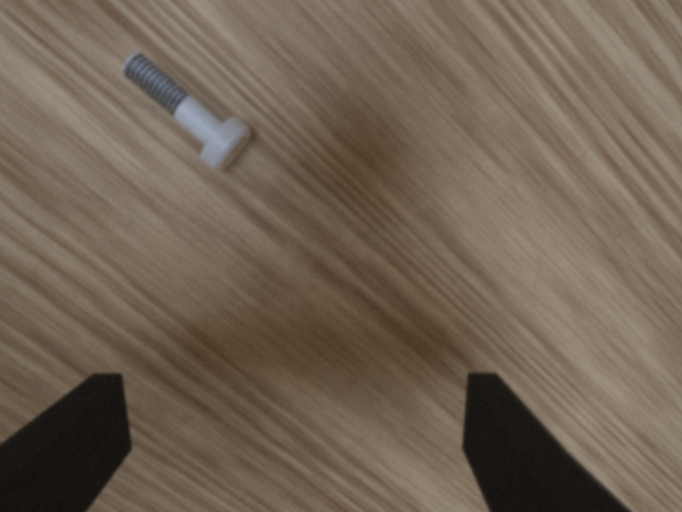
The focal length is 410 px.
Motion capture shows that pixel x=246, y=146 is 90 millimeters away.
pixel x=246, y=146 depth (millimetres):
90
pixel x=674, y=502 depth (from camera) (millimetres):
119
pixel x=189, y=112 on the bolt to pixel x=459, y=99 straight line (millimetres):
57
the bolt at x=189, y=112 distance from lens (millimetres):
80
